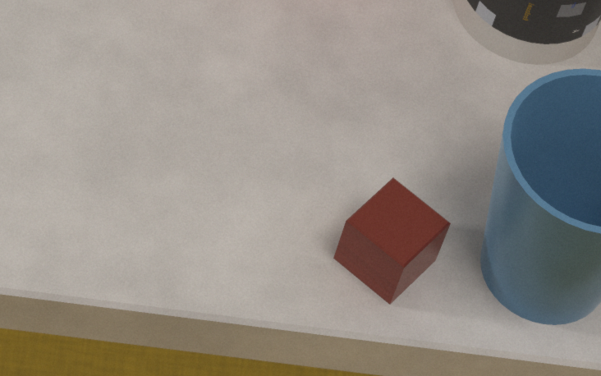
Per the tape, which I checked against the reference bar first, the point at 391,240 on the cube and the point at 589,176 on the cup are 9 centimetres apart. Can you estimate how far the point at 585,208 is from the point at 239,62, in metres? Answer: 0.159
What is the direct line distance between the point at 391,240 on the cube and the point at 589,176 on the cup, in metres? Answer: 0.09
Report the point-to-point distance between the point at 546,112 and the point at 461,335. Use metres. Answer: 0.095
